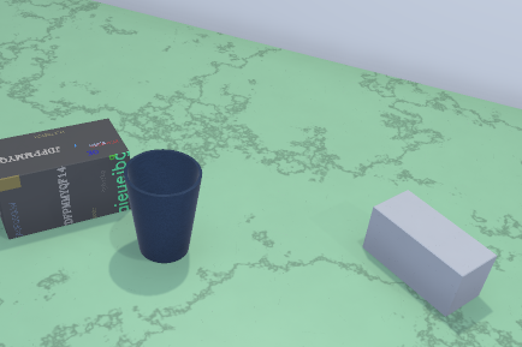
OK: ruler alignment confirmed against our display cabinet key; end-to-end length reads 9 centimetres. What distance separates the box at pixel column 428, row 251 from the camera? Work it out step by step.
True size: about 12.6 cm
Endpoints: (371, 211), (479, 292)
Size in the image = sqrt((479 - 371)^2 + (292 - 211)^2) = 135 px
Focal length: about 690 px
Depth = focal length * true size / size in the image = 690 * 12.6 / 135 = 64.4 cm
